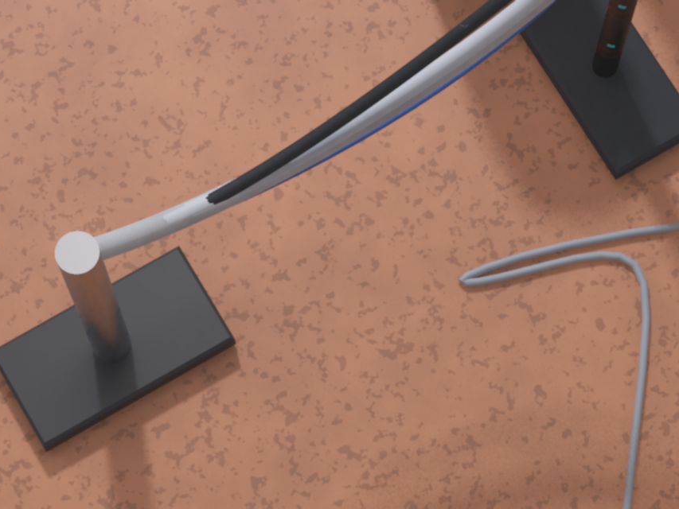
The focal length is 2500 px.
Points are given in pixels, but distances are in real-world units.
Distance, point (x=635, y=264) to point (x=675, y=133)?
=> 0.08 m
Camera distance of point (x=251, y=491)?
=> 1.35 m
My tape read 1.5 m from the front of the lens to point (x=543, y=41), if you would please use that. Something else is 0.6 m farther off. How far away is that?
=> 2.1 m
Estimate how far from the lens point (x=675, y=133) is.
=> 1.48 m
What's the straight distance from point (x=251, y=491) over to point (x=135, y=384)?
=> 0.09 m
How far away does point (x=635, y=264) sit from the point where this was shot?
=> 1.47 m
